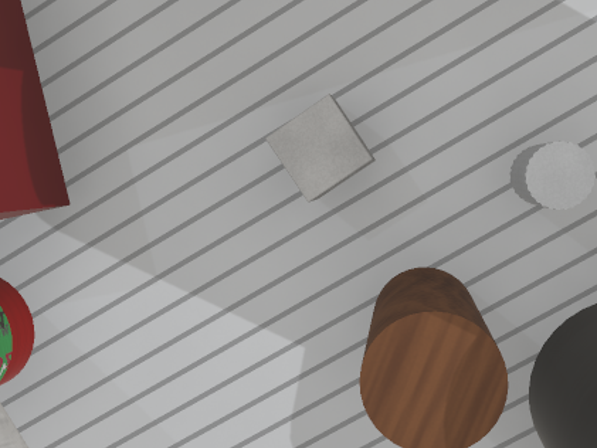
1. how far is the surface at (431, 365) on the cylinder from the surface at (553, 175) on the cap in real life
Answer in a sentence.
In the real scene, the surface at (553, 175) on the cap and the surface at (431, 365) on the cylinder are separated by 7.9cm, point to point.
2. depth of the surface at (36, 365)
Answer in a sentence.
The distance between the lens and the surface at (36, 365) is 27.3cm.
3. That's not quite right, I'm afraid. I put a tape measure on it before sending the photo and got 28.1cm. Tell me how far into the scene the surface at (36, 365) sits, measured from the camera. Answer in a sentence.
The surface at (36, 365) has a depth from the camera of 28.1cm.
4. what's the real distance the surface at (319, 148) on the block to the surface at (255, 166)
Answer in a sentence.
As the crow flies, the surface at (319, 148) on the block to the surface at (255, 166) is 4cm.
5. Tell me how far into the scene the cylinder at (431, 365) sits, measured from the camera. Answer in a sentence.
Relative to the camera, the cylinder at (431, 365) sits at a depth of 17.4cm.
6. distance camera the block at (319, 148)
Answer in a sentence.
Seen from the camera, the block at (319, 148) lies at a depth of 22.7cm.
